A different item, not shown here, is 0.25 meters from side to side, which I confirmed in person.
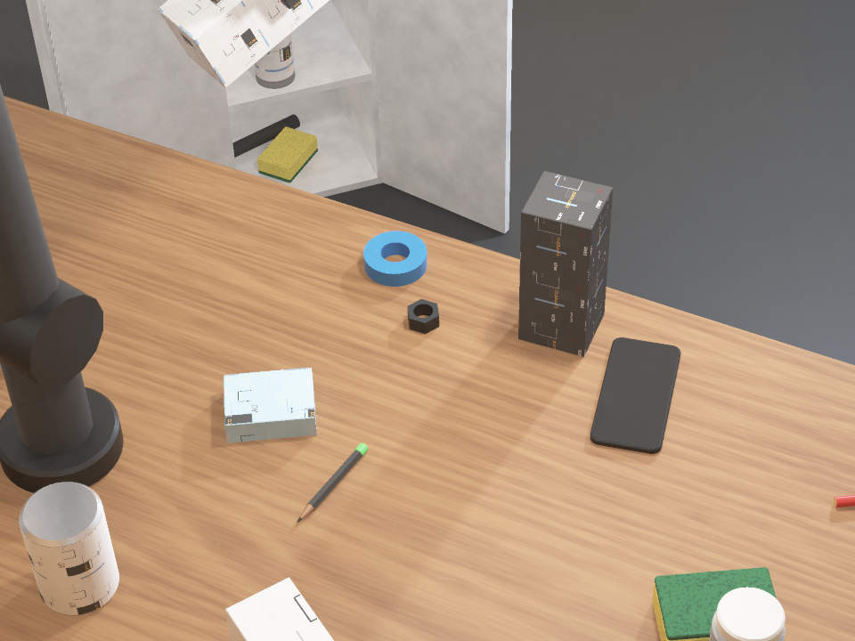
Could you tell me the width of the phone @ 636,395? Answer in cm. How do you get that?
Distance from the camera ≈ 178.2 cm
Edge pixels: (601, 388), (670, 402)
Size in the image = √((670 - 601)² + (402 - 388)²) = 70 px
Focal length ≈ 1760 px
Real size = distance from the camera · size in the image / focal length = 178.2 · 70 / 1760 = 7.1 cm
